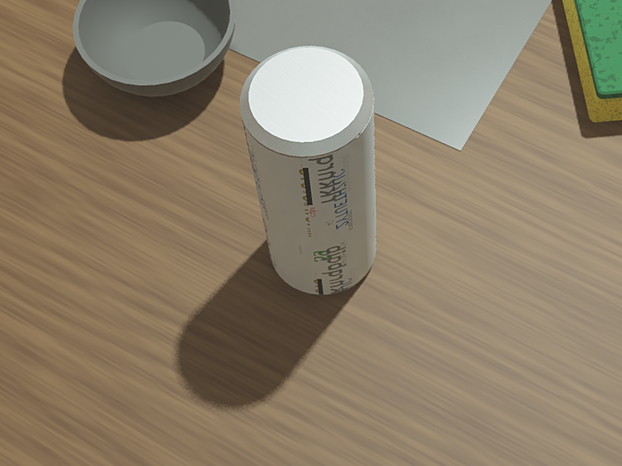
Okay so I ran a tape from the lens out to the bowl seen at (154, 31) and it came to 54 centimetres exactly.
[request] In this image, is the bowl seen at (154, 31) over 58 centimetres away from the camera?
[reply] no
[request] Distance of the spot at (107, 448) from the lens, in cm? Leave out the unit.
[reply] 44
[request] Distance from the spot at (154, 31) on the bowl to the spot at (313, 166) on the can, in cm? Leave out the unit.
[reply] 20
